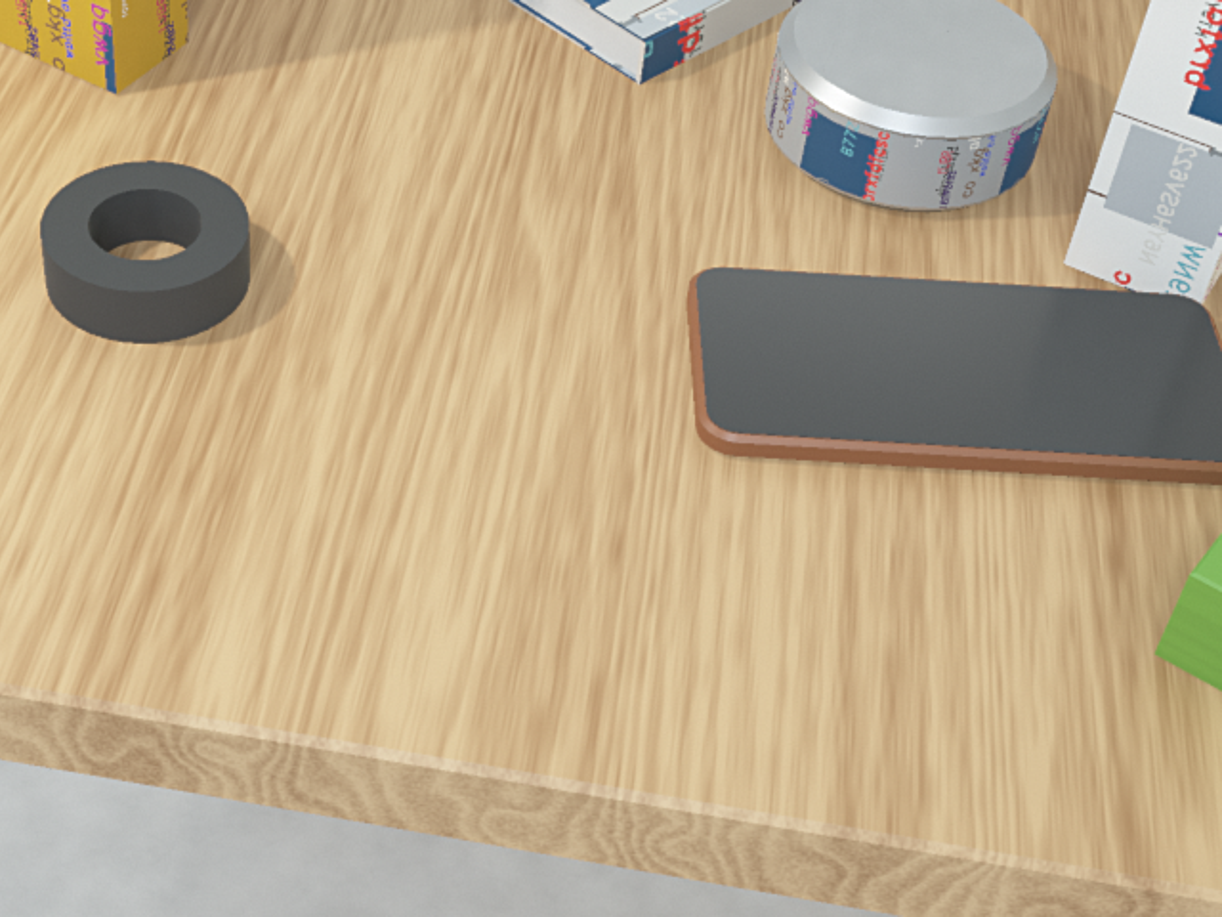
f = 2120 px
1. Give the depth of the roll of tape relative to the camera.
Close to 57.7 centimetres.
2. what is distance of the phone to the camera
The depth is 58.1 centimetres.
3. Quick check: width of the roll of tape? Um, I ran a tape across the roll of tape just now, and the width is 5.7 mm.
Roughly 5.7 centimetres. The 5.7 mm figure must have the wrong number or unit.
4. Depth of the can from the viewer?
Around 62.6 centimetres.
